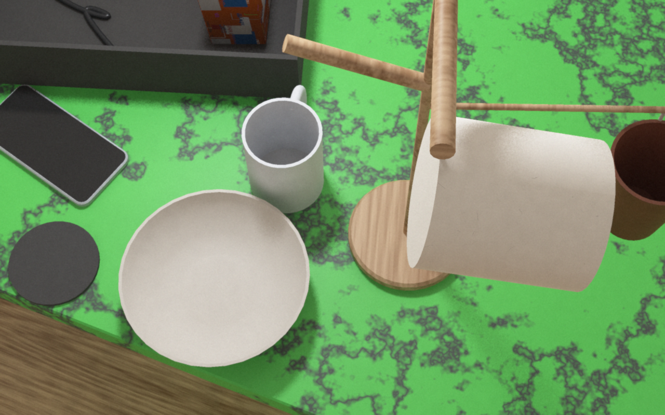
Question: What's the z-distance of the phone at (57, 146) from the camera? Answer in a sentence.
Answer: It's roughly 108 centimeters from the lens.

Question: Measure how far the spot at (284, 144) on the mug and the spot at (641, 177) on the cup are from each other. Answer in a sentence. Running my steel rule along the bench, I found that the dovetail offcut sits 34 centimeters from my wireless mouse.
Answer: My estimate is 37 centimeters.

